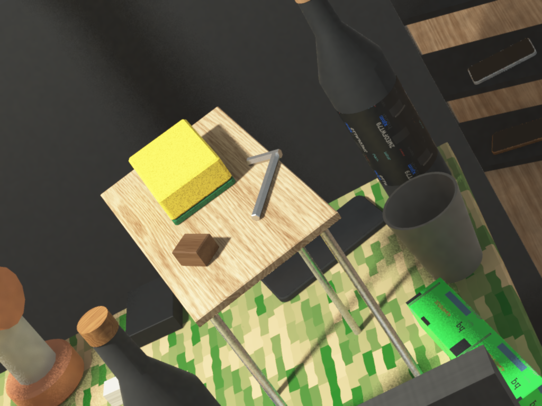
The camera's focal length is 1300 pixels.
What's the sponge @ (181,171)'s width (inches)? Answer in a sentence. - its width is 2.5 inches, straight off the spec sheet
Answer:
Measured across, the sponge @ (181,171) comes to 2.5 inches.
